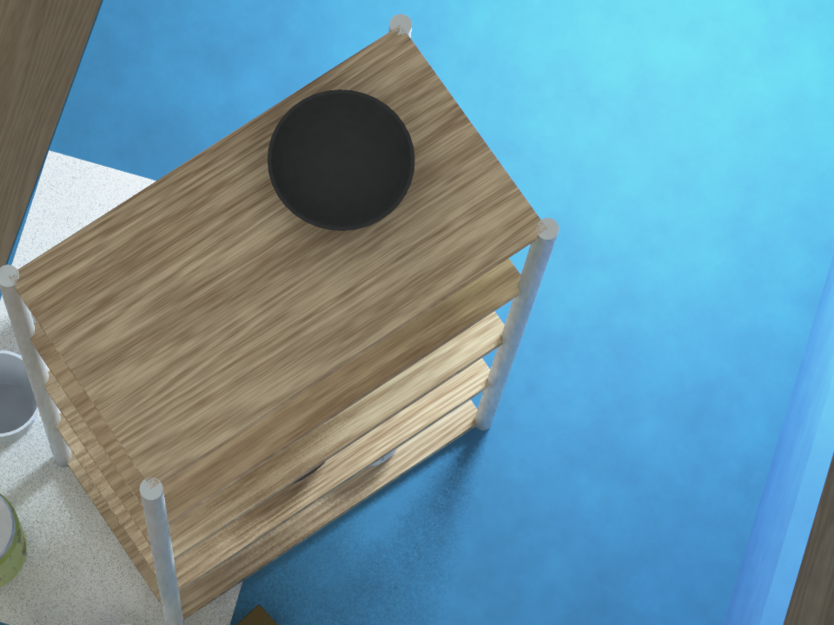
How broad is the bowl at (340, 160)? about 0.12 m
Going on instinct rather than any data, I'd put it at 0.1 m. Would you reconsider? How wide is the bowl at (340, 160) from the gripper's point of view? about 0.12 m
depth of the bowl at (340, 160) about 2.5 m
